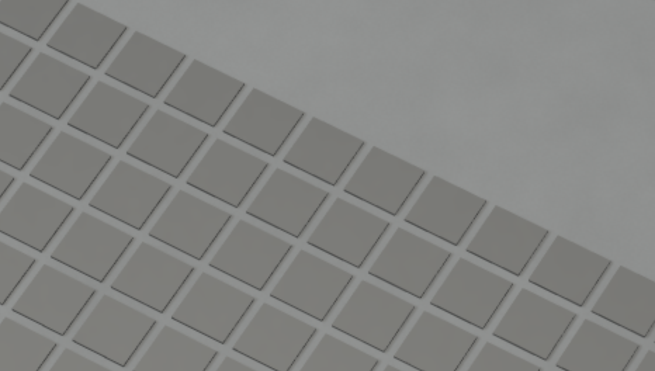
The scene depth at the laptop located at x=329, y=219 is 1199 mm.
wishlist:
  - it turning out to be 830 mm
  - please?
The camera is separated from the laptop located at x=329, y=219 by 1199 mm.
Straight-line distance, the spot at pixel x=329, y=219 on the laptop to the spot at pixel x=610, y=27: 99 mm.
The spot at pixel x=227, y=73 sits 1226 mm from the camera.
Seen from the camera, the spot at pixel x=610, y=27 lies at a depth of 1231 mm.
